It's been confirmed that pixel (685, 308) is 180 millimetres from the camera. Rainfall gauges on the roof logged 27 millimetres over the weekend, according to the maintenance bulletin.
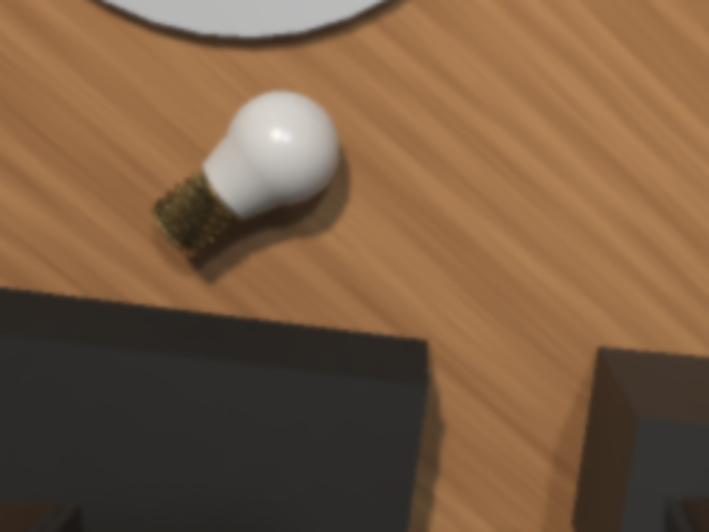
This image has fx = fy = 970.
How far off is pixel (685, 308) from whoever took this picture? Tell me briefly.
Depth: 180 millimetres.
